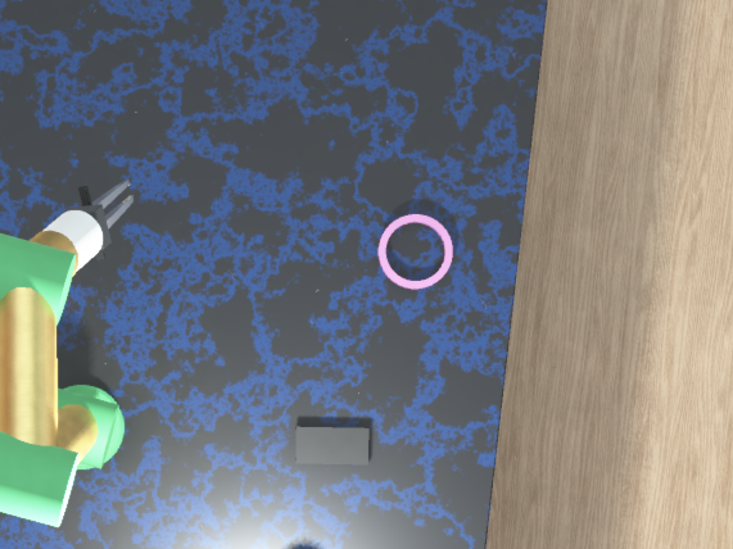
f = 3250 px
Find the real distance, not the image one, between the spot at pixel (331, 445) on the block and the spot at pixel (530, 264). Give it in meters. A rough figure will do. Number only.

0.8

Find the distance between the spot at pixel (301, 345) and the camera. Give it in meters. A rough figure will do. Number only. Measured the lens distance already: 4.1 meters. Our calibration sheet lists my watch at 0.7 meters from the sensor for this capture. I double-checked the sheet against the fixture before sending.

4.1

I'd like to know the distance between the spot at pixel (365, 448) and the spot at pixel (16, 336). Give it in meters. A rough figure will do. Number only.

0.7

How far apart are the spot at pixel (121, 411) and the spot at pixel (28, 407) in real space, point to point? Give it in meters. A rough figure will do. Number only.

0.7

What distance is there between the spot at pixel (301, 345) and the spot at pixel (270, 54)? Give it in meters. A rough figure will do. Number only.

0.4

